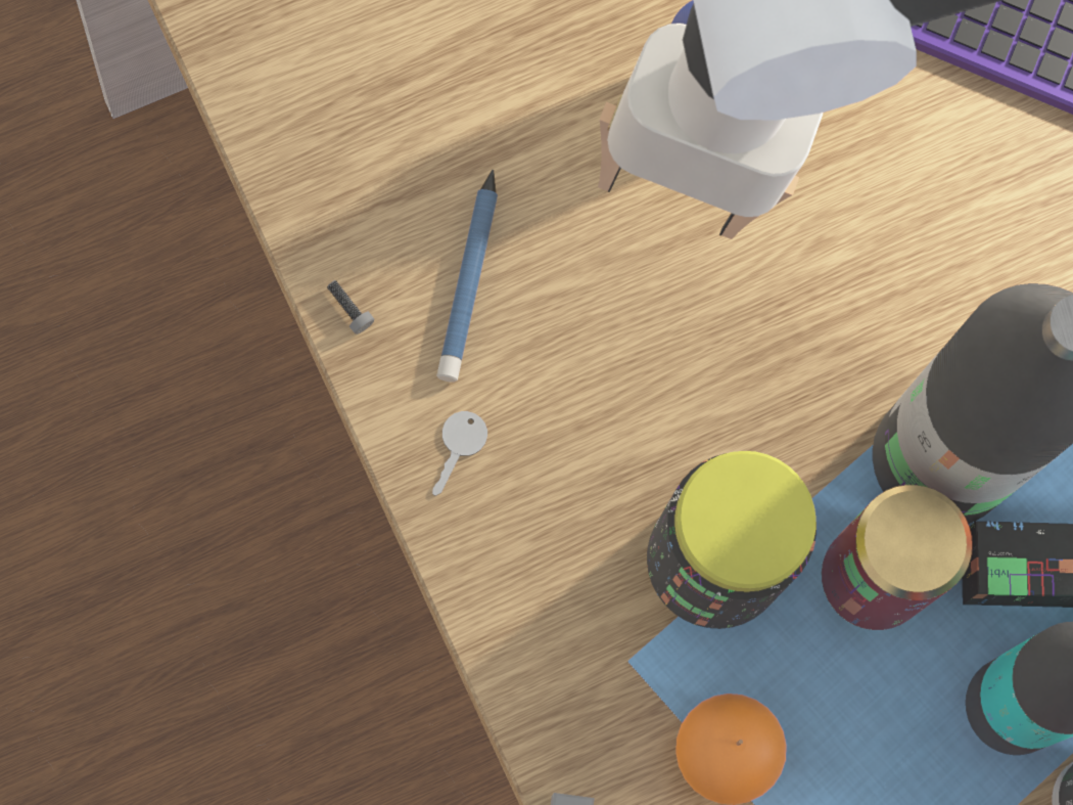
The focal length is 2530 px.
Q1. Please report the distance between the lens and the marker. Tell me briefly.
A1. I'd estimate 1.57 meters.

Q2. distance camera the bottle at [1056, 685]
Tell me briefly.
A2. Somewhere near 1.37 meters.

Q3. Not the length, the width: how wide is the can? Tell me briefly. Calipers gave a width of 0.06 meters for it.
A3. 0.06 meters

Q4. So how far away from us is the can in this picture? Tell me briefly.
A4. Depth: 1.34 meters.

